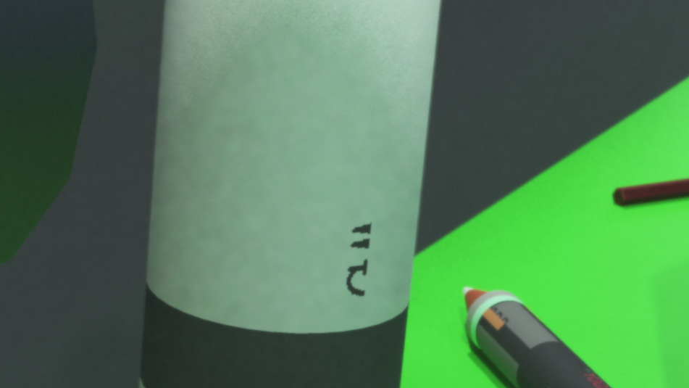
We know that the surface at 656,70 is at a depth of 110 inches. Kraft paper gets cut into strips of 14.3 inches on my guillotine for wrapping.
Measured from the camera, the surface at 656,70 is 110 inches away.
